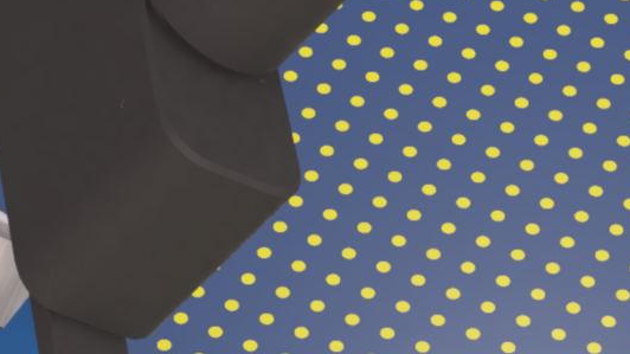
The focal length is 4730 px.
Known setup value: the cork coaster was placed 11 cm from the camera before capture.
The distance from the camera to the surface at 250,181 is 102 cm.
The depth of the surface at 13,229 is 104 cm.
